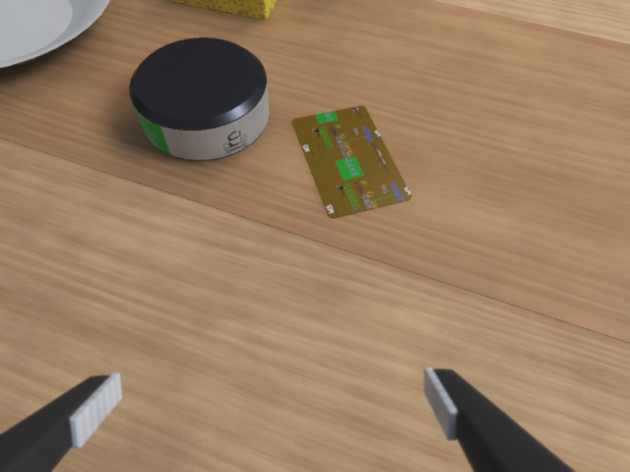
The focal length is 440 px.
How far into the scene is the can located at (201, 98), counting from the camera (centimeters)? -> 26.5 cm.
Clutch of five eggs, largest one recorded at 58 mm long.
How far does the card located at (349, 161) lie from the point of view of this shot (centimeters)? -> 28.7 cm.
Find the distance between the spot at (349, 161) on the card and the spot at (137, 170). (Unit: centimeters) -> 13.5 cm.
